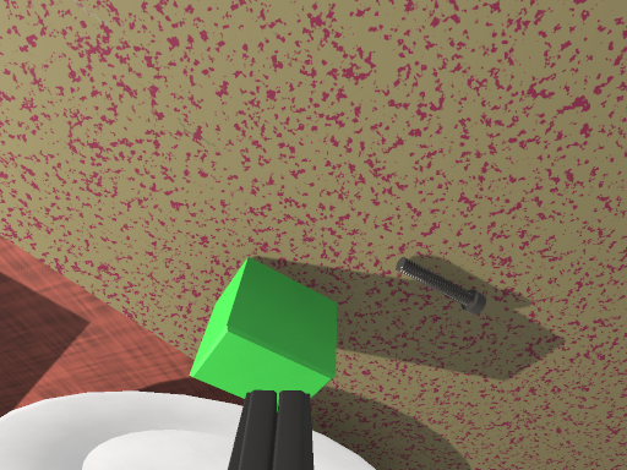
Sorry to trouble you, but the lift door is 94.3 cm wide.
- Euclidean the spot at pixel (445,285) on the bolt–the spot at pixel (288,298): 6.1 cm
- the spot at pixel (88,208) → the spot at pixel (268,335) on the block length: 8.5 cm
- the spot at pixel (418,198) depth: 14.7 cm
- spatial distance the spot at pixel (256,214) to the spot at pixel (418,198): 6 cm
